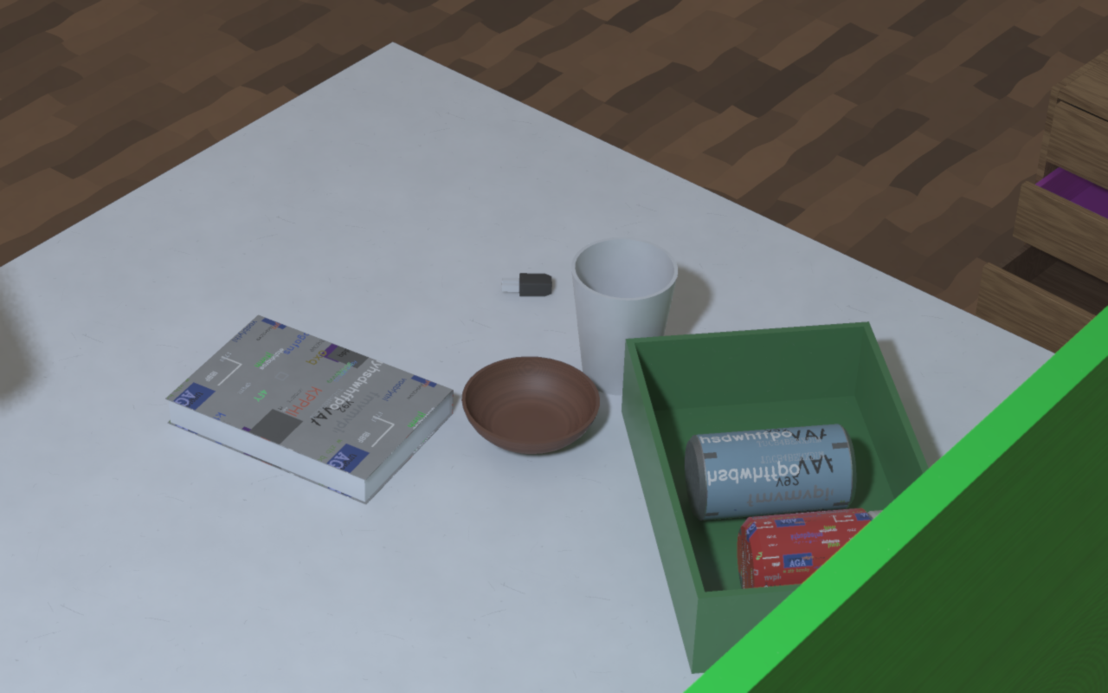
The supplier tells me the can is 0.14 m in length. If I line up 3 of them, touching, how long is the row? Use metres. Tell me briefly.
That would be 0.42 m.
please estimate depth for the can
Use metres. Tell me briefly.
The camera is 2.05 m from the can.
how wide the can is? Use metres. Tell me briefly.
0.07 m wide.
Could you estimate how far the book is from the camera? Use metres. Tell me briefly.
Depth: 2.15 m.
